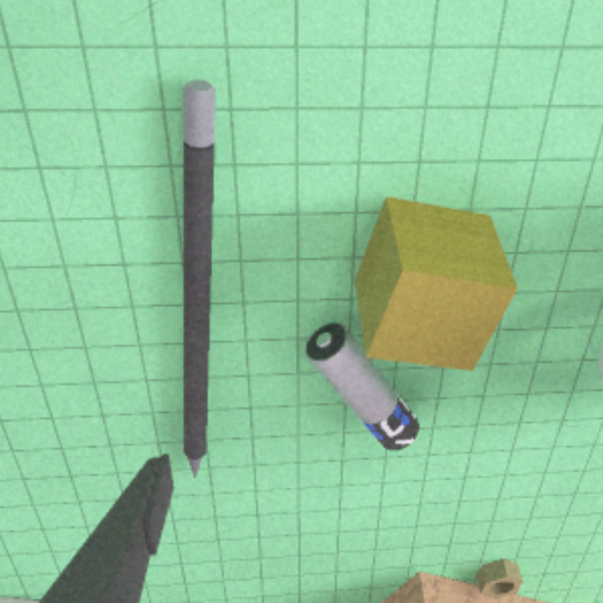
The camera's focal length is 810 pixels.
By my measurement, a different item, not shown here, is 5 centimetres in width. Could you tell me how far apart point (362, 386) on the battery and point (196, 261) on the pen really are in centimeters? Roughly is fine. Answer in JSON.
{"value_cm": 6}
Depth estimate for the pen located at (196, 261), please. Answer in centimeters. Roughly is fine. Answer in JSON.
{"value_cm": 21}
